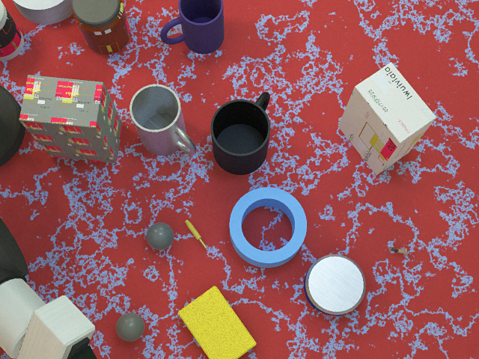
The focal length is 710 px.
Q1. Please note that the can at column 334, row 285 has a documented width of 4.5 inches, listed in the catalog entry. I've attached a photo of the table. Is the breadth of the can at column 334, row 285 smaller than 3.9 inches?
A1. no

